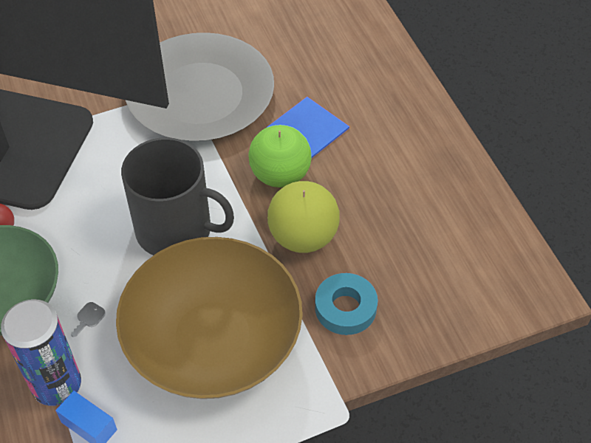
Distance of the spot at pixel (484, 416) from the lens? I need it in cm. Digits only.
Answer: 176.3
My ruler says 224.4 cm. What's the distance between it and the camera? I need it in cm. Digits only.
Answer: 224.4
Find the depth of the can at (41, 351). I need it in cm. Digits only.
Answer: 113.8
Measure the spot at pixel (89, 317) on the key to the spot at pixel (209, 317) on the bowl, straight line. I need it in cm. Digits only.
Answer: 17
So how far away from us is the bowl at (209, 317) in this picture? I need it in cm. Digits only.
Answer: 133.2
